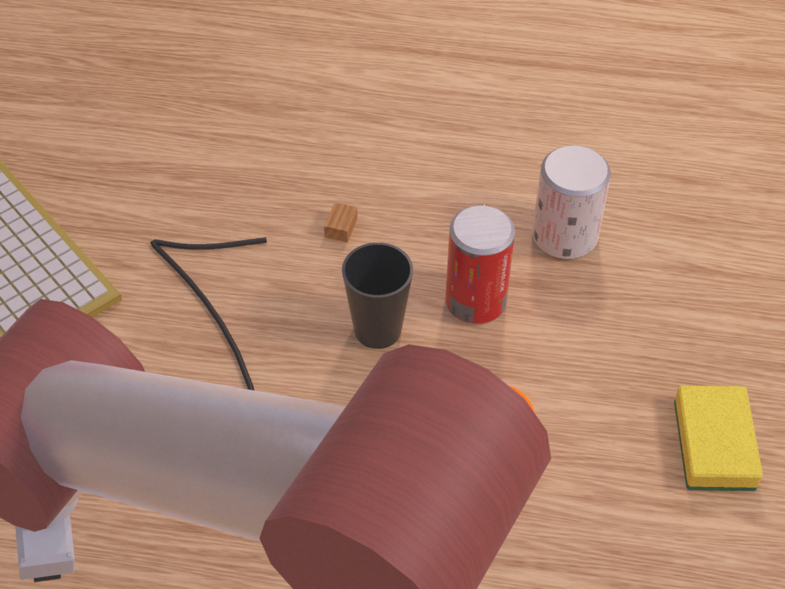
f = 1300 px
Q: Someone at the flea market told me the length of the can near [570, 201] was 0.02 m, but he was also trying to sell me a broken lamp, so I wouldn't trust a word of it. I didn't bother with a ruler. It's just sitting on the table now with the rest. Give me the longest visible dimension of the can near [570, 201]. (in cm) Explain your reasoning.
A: Distance ~ 141.3 cm
Endpoints: (559, 258), (580, 147)
Apparent span = sqrt((580 - 559)**2 + (258 - 147)**2) = 113 px
Actual span = distance * apparent span / focal length = 141.3 * 113 / 1300 = 12.3 cm
